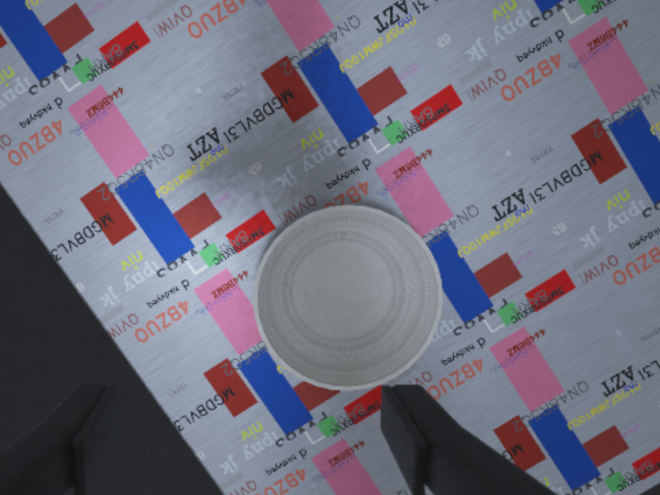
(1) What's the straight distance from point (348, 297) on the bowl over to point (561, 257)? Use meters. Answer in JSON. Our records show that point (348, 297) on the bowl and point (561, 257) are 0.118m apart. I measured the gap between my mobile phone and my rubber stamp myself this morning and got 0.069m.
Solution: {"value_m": 0.118}
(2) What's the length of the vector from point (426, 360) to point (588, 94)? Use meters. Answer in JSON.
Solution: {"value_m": 0.166}
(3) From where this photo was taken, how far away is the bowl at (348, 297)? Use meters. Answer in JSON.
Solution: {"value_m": 0.379}
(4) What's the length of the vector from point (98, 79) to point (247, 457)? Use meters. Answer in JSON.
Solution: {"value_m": 0.226}
